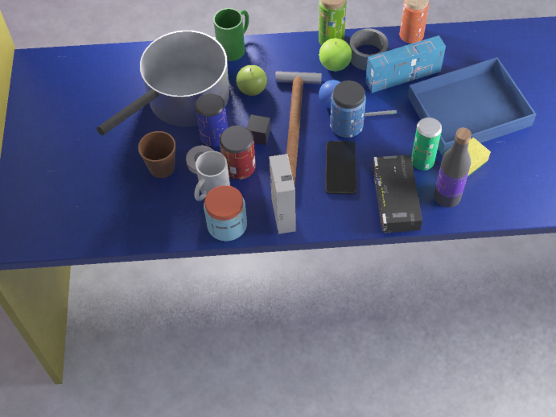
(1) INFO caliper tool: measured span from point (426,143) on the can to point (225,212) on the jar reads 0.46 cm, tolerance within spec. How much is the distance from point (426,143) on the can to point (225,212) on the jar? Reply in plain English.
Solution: Roughly 0.46 m. The 0.46 cm figure must have the wrong number or unit.
